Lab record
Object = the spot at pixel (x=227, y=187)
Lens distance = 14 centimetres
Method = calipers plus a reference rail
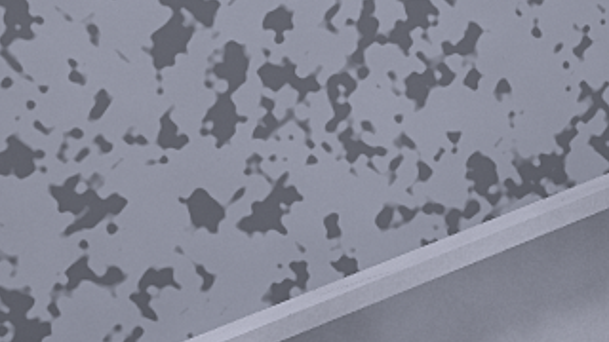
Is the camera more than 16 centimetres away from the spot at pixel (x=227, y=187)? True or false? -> false
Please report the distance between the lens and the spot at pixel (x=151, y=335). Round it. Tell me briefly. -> The depth is 14 centimetres.
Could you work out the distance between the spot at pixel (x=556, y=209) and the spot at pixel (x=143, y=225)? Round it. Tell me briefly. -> 8 centimetres
